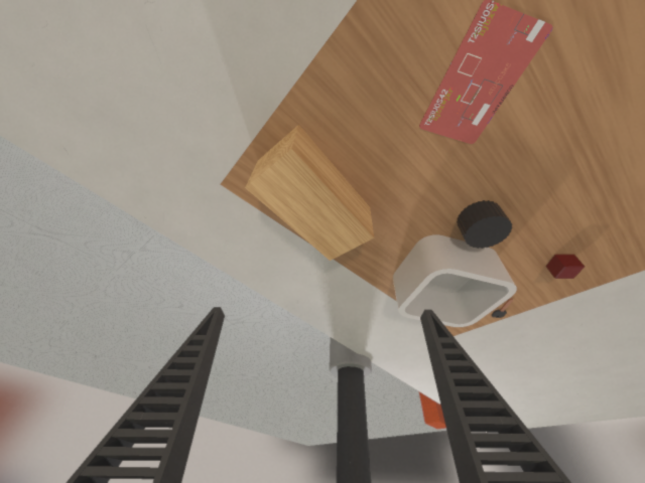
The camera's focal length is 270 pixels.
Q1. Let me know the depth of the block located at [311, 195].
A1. 0.227 m

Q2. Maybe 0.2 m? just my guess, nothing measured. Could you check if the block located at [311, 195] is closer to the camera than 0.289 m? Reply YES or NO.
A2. YES

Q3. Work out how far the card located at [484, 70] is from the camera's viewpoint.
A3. 0.2 m

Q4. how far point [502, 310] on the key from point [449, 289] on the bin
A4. 0.107 m

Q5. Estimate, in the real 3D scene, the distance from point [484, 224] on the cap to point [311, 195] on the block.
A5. 0.177 m

